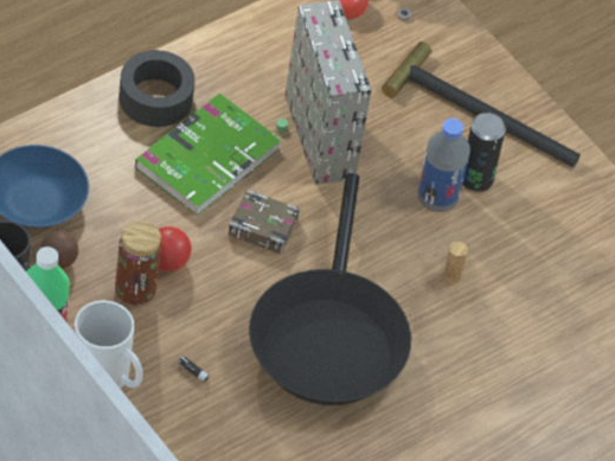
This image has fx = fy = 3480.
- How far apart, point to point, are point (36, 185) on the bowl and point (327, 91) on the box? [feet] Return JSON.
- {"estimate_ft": 1.5}
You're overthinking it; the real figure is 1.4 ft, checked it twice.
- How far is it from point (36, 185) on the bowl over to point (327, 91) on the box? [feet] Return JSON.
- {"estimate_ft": 1.4}
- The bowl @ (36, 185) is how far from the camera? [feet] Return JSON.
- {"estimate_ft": 15.6}
